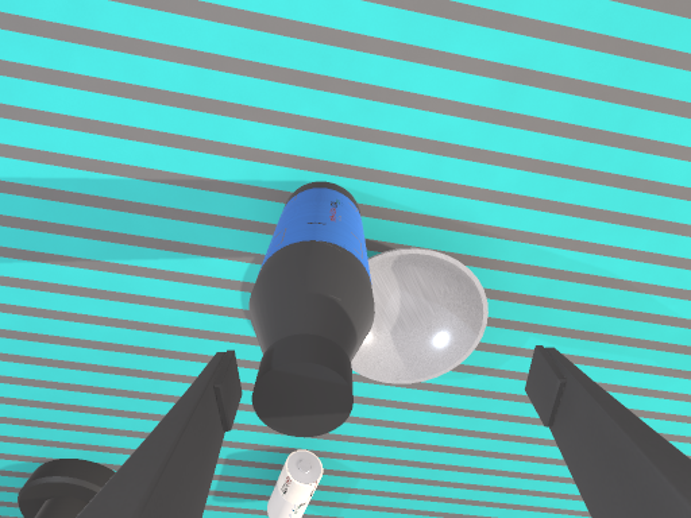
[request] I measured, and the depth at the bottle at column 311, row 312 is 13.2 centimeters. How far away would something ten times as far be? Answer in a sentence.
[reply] That would be 132 centimeters.
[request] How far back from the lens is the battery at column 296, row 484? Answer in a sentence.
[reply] Measured from the camera, the battery at column 296, row 484 is 32.2 centimeters away.
